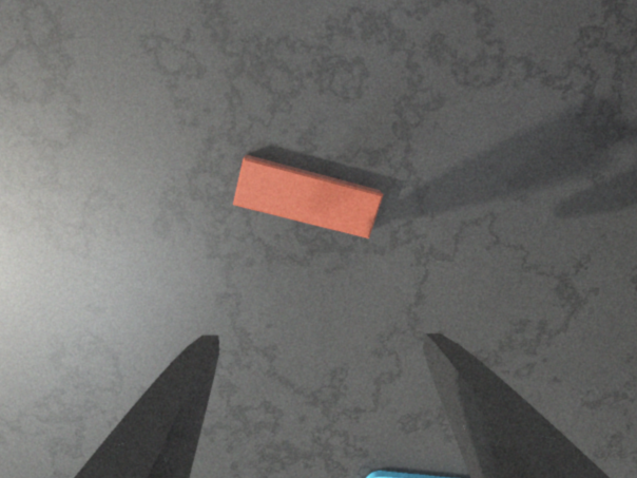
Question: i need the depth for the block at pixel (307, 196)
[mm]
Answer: Maybe 227 millimetres.

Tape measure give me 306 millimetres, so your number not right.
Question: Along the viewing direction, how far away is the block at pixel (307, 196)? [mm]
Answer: 306 millimetres from the camera.

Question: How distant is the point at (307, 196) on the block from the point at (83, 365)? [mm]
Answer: I get 242 millimetres.

